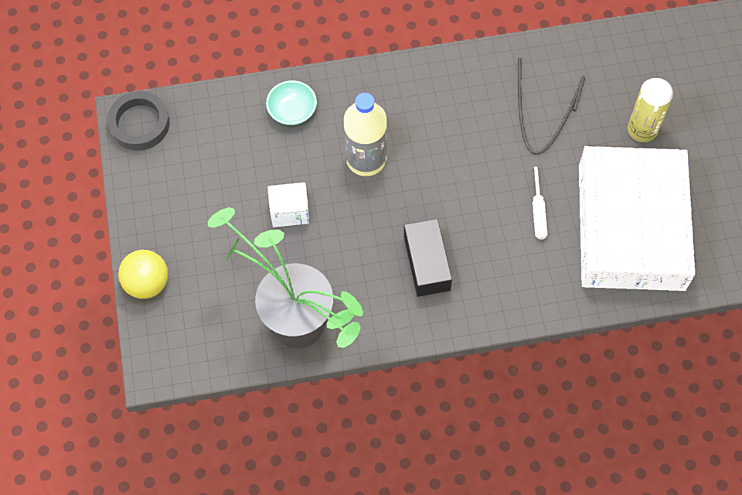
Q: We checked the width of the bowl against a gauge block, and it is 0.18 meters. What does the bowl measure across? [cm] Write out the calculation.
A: Real span ≈ 18.0 cm (given)
No estimate is needed, so the answer is 18.0 cm.
